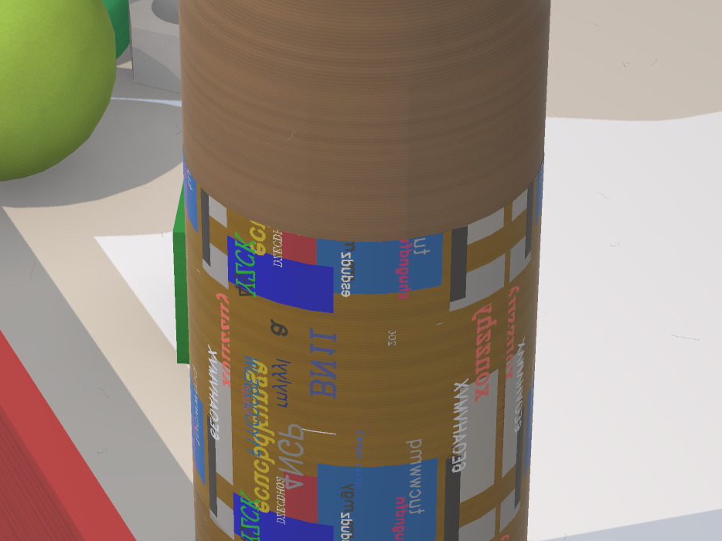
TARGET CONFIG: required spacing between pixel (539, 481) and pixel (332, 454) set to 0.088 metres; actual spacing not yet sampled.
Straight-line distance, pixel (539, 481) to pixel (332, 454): 0.158 metres.
